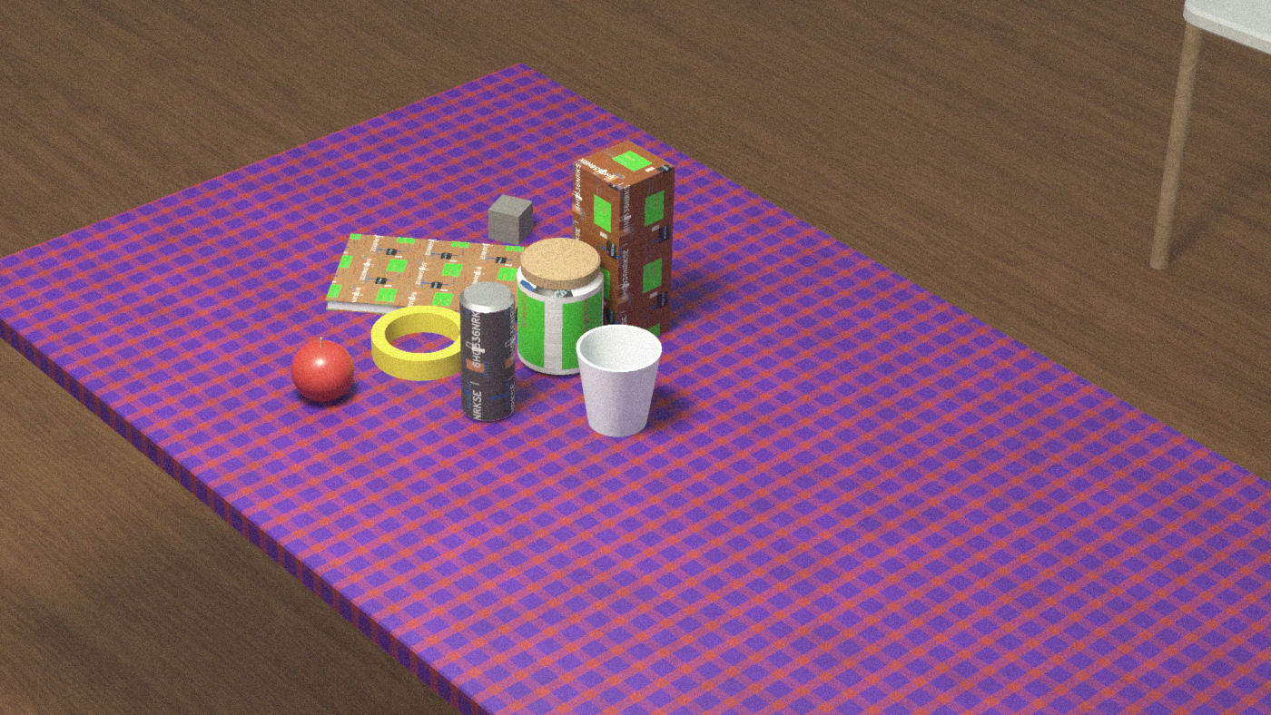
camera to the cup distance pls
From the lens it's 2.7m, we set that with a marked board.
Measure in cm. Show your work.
Depth = 270.0 cm (your figure)
There's nothing to calculate: the depth is 270.0 cm.
